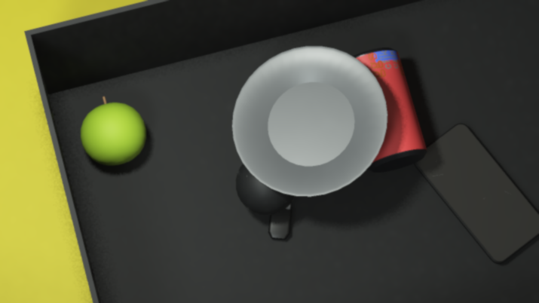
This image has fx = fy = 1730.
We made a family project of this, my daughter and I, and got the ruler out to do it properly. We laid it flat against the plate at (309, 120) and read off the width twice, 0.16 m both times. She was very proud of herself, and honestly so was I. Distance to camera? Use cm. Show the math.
Actual size: about 16.0 cm (from the question)
Edge pixels: (254, 176), (364, 65)
Size in pixels = sqrt((364 - 254)^2 + (176 - 65)^2) = 156 px
Depth = focal length * actual size / size in pixels = 1730 * 16.0 / 156 = 177.4 cm
